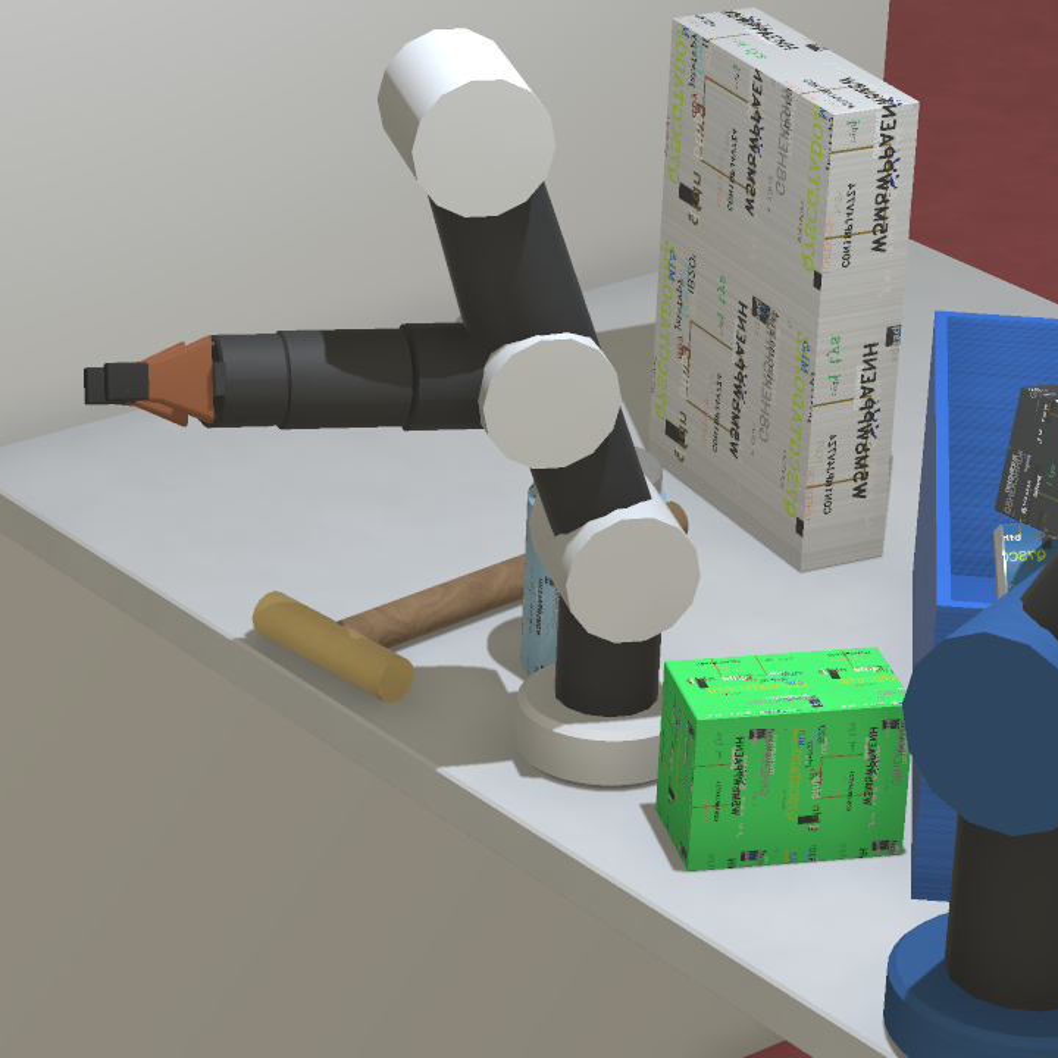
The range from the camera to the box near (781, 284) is 8.4 feet.
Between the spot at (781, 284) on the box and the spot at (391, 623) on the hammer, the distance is 1 foot.
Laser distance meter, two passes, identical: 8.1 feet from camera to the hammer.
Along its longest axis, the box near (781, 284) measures 1 foot.
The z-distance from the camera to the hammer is 8.1 feet.
